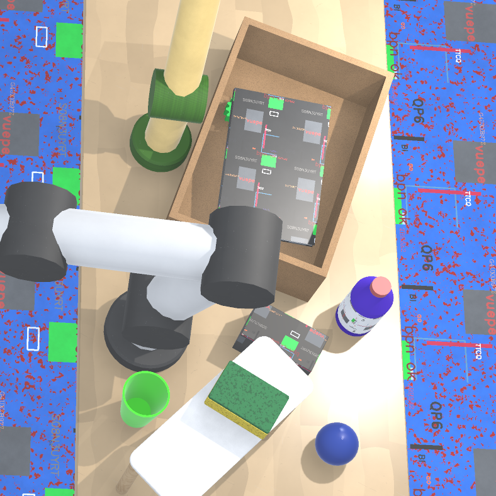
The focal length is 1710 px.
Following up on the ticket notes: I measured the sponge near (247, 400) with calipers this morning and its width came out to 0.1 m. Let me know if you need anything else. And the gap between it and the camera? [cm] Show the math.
Physical size = 10.0 cm (from the question)
Opposite edges: (217, 381), (276, 418)
Apparent size = √((276 − 217)² + (418 − 381)²) = 70 px
Distance from the camera = focal length × physical size / apparent size = 1710 × 10.0 / 70 = 244.3 cm
